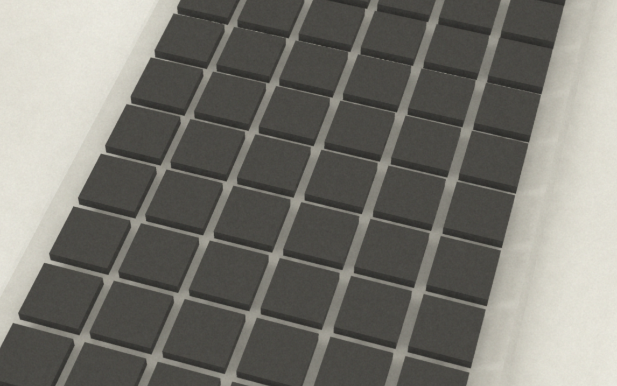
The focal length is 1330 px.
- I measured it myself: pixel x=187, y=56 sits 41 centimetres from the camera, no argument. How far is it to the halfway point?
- 20.5 centimetres
